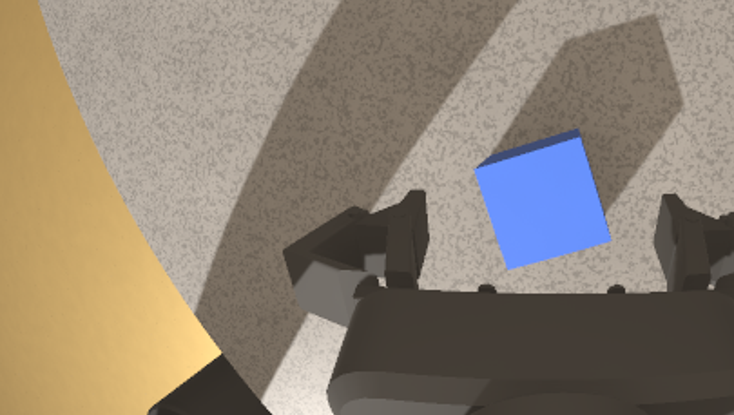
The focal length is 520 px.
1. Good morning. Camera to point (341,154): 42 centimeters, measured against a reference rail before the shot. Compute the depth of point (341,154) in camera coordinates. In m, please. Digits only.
0.42
